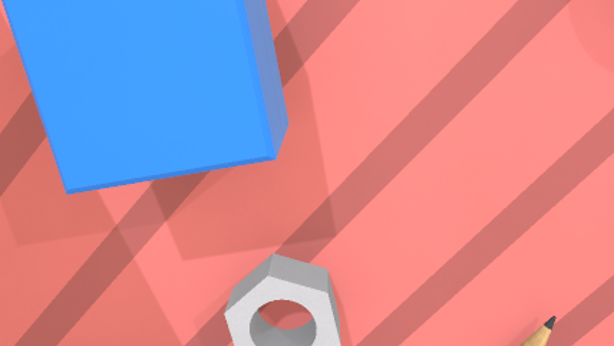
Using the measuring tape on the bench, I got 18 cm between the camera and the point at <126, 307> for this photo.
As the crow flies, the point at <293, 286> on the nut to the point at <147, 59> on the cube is 7.8 cm.
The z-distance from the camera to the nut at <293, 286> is 15.7 cm.
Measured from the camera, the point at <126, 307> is 18 cm away.
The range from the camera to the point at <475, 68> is 15.6 cm.
